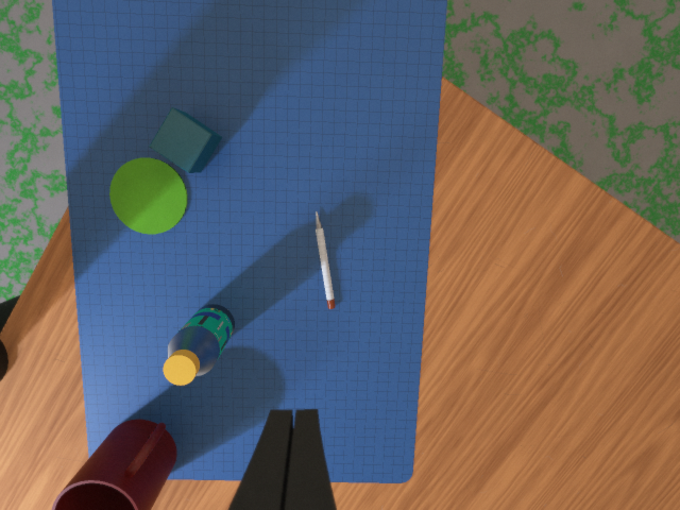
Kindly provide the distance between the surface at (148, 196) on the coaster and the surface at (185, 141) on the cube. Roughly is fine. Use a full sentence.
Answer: The 3D distance between the surface at (148, 196) on the coaster and the surface at (185, 141) on the cube comes to 0.09 meters.
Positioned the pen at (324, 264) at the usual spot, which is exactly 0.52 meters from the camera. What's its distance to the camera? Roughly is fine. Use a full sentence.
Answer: The distance between the lens and the pen at (324, 264) is 0.52 meters.
